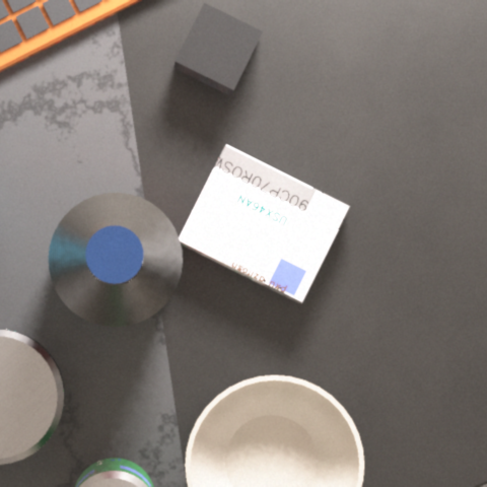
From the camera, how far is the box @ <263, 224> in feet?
5 feet
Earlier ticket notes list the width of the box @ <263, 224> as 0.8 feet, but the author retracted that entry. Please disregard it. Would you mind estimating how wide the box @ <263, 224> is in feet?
0.3 feet
